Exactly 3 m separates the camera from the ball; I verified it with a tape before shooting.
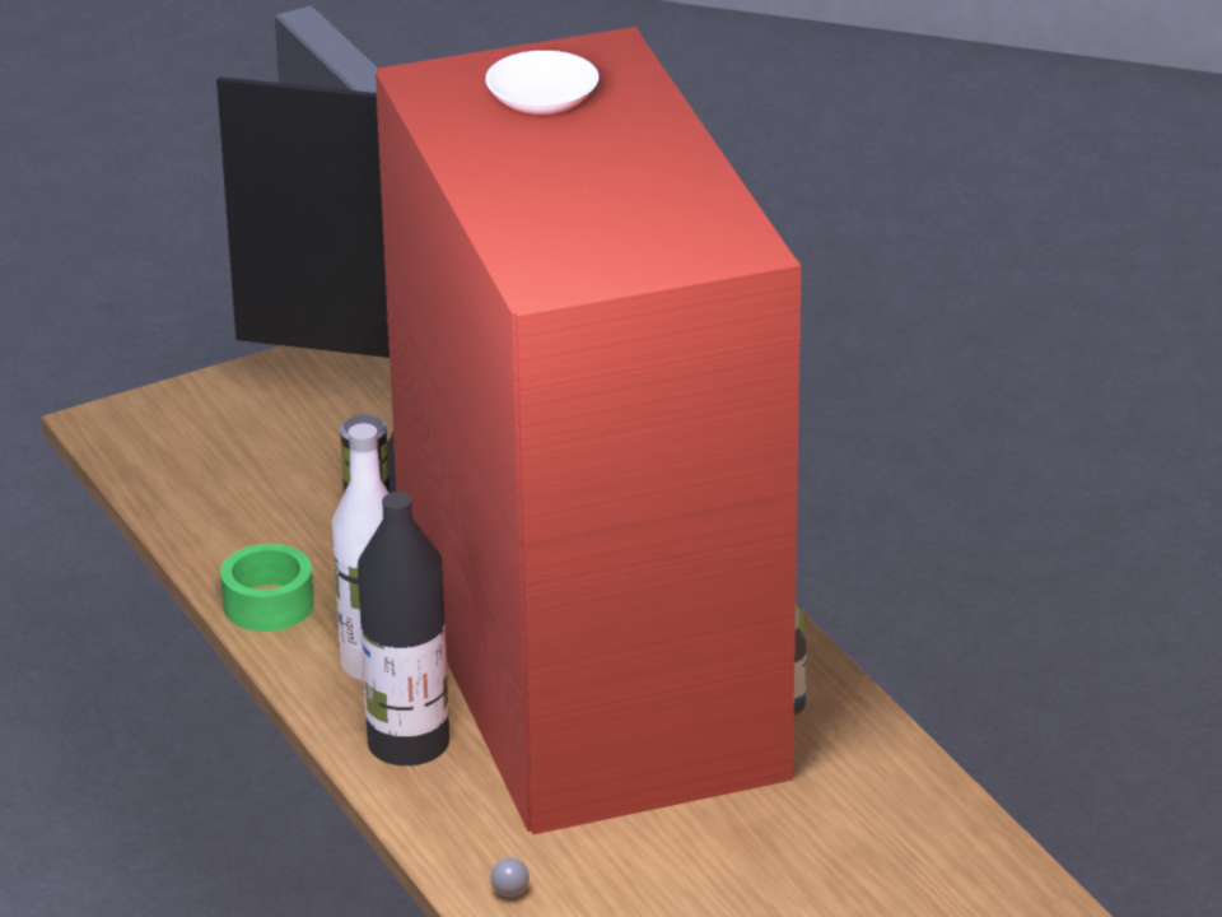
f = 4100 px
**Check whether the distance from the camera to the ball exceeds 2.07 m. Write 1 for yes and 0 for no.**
1

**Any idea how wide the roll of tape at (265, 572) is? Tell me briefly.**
0.07 m

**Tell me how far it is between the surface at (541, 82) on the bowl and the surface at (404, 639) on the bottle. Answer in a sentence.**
I get 0.43 m.

